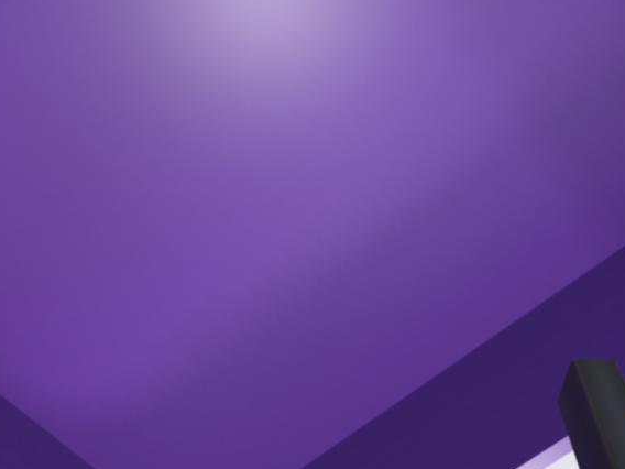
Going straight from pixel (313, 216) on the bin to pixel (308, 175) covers 0.6 inches.
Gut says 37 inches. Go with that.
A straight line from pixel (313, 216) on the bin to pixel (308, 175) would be 0.6 inches long.
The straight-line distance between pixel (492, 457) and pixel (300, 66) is 5.6 inches.
